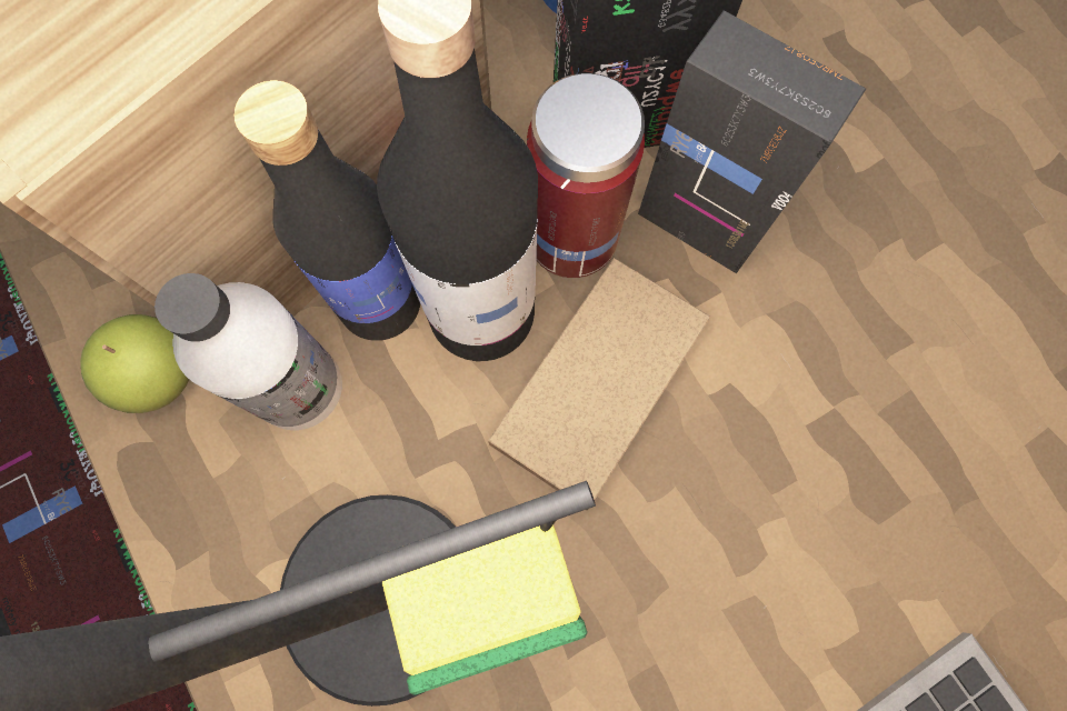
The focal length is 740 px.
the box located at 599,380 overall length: 15.6 cm
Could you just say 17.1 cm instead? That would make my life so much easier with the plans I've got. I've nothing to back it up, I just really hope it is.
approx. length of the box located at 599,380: 15.6 cm
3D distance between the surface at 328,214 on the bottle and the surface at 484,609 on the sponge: 20.8 cm
